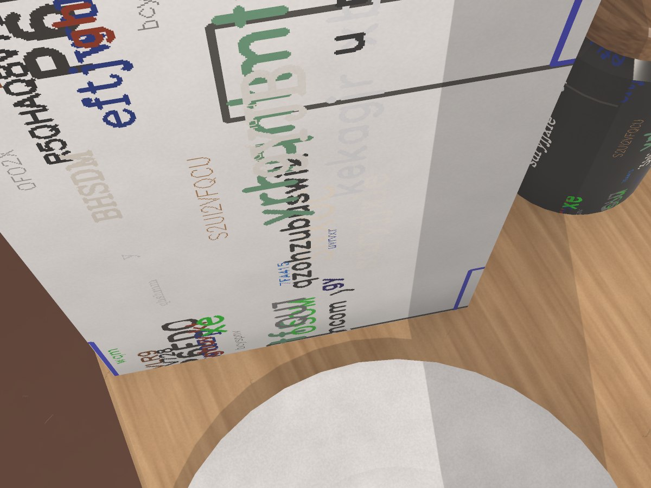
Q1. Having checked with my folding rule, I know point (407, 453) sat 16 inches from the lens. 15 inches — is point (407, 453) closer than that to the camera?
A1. No.

